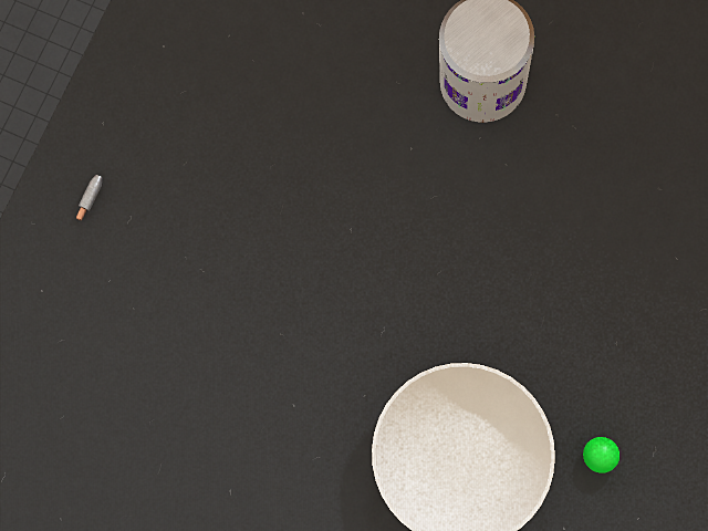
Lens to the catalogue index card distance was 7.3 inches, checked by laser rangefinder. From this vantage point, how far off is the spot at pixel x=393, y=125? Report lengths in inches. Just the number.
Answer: 40.9
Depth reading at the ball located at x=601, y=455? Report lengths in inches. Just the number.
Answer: 37.2
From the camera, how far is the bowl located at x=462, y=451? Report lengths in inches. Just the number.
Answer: 38.5
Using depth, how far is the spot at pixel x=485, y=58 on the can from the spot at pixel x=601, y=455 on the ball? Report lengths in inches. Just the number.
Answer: 12.7
